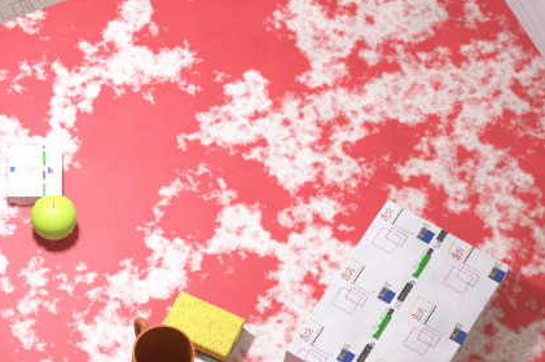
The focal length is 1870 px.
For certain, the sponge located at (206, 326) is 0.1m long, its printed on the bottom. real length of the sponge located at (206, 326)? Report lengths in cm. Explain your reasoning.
True size ~ 10.0 cm (given)
There's nothing to calculate: the length is 10.0 cm.
